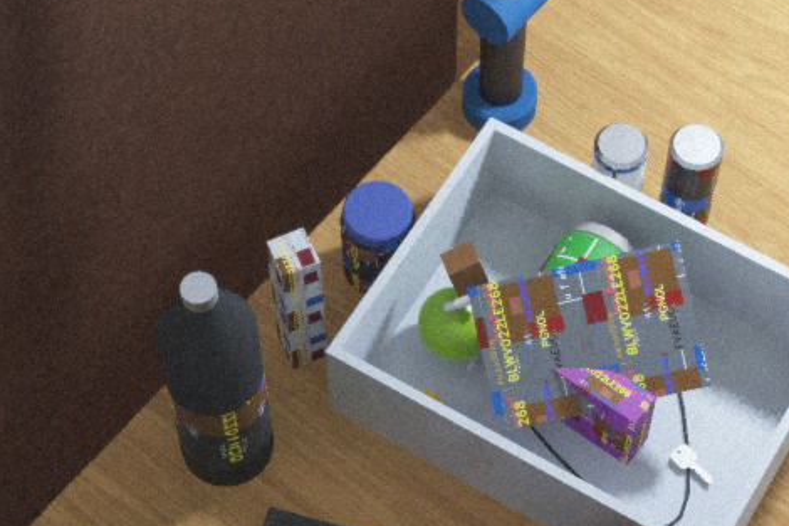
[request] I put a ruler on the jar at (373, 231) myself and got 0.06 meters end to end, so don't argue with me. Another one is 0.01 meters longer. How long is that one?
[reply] 0.07 meters
